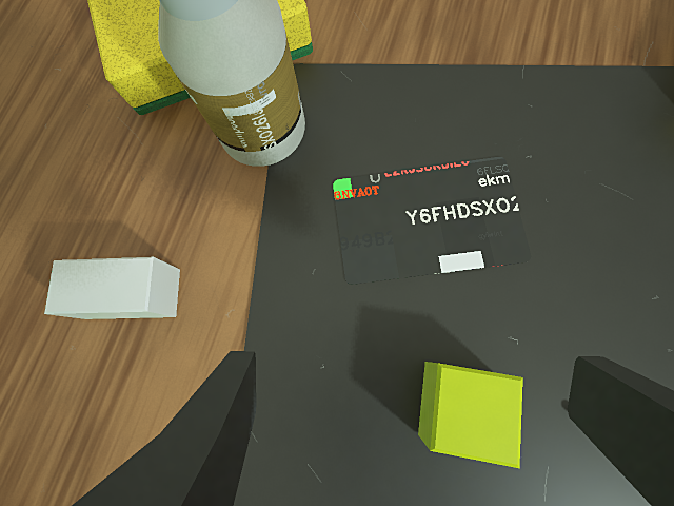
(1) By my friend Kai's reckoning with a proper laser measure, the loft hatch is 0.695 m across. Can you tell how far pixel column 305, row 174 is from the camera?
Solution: 0.196 m
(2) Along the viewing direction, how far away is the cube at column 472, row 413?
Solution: 0.136 m
